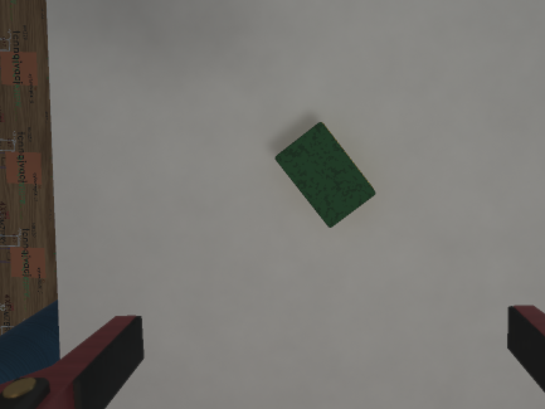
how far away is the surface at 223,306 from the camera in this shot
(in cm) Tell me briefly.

That's 43.2 cm.

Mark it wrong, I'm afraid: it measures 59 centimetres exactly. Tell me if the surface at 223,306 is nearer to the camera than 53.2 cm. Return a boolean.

False

